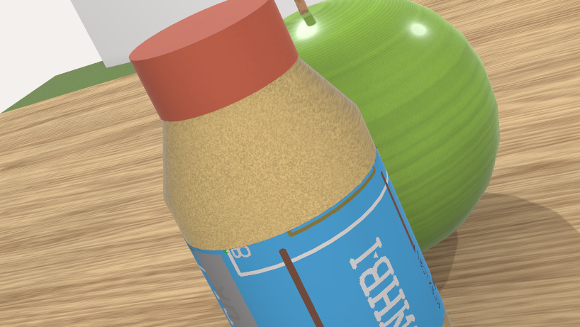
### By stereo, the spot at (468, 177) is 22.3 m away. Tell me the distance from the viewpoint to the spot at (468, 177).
I think there's been a mix-up: it looks like 22.3 centimeters, not 22.3 m.

